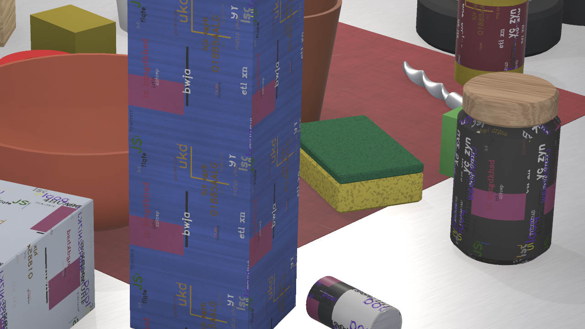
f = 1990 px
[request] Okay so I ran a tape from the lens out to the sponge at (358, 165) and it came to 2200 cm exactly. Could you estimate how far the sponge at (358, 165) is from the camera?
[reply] I think there's been a mix-up: it looks like 124.8 cm, not 2200 cm.
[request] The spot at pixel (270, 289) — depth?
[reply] Approximately 108.3 cm.
